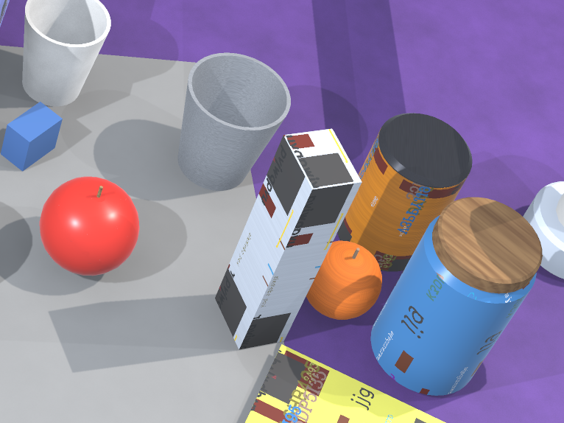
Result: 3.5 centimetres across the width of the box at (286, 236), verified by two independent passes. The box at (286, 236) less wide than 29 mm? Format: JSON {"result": false}
